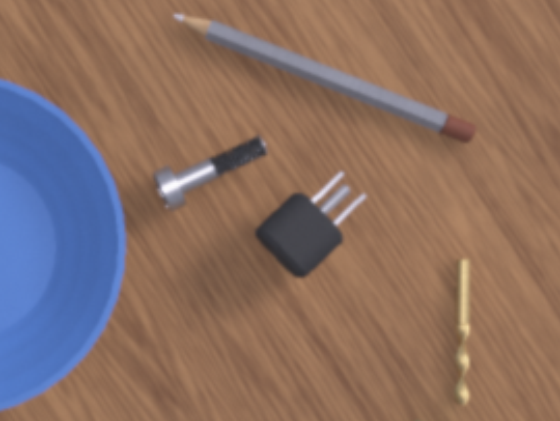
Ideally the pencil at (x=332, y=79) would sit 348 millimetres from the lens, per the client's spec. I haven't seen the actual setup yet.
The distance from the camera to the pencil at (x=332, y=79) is 386 millimetres.
